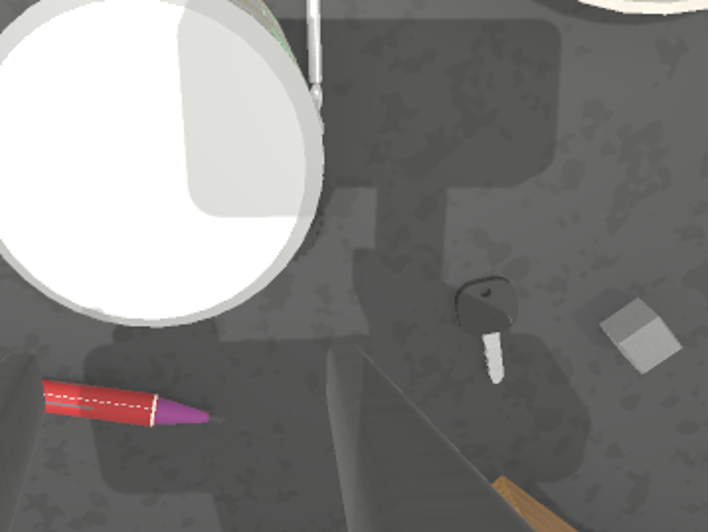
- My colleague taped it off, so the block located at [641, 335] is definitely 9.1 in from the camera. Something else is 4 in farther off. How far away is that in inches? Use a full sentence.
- Going by the figure you gave, it's 13.1 in.
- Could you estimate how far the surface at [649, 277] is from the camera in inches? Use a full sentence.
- Seen from the camera, the surface at [649, 277] lies at a depth of 9.5 in.
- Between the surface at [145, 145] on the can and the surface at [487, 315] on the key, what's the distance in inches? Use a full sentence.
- The straight-line distance between the surface at [145, 145] on the can and the surface at [487, 315] on the key is 5.7 in.
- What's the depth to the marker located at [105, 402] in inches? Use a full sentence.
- The range from the camera to the marker located at [105, 402] is 8.8 in.
